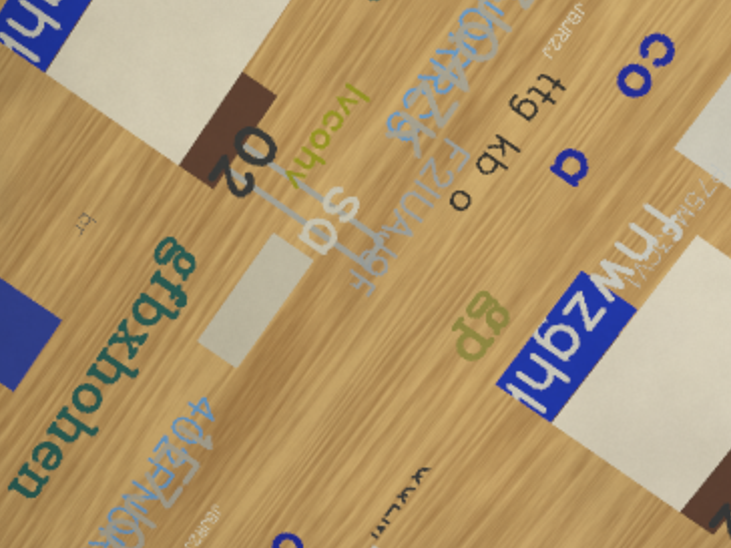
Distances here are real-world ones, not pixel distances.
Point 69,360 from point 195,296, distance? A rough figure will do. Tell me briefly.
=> 4 centimeters
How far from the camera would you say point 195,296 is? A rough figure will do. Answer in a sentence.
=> Point 195,296 sits about 28 centimeters away.
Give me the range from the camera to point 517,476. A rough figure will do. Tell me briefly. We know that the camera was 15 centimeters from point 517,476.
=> According to the information above, 15 centimeters.
